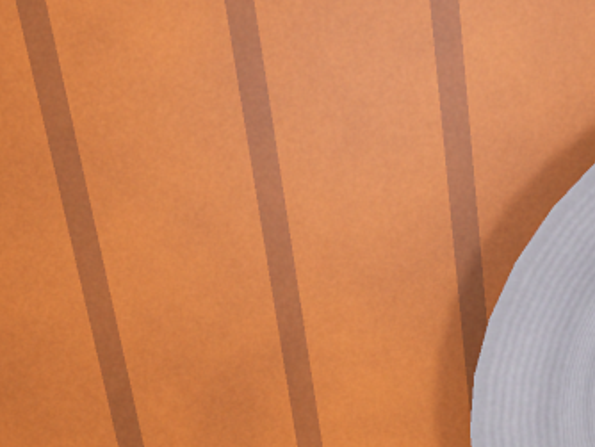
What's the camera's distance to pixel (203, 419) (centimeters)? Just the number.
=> 22.3
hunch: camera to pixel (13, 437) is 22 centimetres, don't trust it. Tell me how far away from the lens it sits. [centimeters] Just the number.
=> 22.1
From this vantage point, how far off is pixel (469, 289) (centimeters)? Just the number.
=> 22
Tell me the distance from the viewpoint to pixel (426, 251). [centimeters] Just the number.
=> 21.7
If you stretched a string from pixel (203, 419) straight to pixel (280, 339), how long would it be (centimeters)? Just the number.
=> 3
